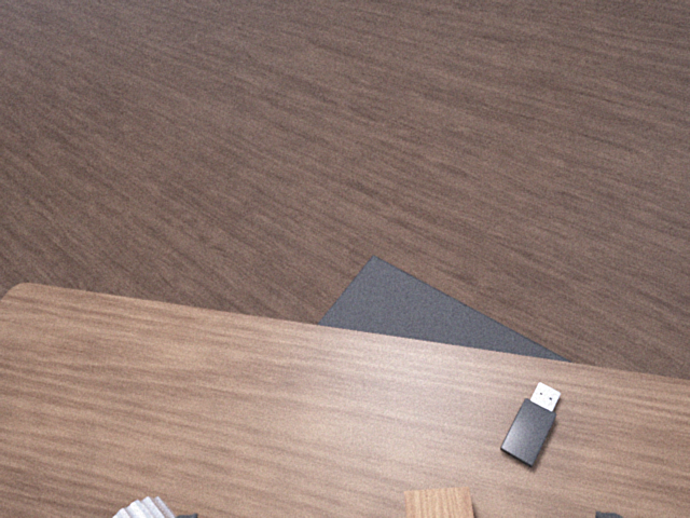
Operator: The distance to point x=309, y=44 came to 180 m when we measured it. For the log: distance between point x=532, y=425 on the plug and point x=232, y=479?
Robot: I get 17.5 cm.
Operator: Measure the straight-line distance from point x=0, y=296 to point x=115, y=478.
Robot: 150.7 cm
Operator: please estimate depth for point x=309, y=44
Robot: About 184.9 cm, going by the photo. Is 180 m a typo?
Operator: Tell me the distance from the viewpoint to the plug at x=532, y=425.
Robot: Roughly 26.7 cm.
